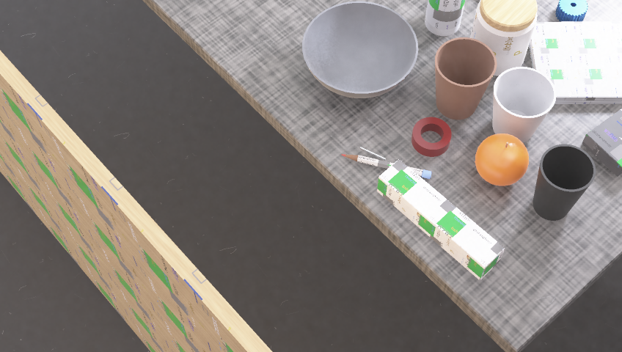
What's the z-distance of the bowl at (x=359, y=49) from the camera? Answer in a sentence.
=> The bowl at (x=359, y=49) has a depth from the camera of 1.41 metres.
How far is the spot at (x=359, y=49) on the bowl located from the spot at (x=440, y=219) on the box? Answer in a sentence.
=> Measured in 3D, the distance from the spot at (x=359, y=49) on the bowl to the spot at (x=440, y=219) on the box is 0.32 metres.
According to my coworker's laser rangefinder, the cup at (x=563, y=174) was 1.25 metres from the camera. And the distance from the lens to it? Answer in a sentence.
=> The depth of the cup at (x=563, y=174) is 1.25 metres.
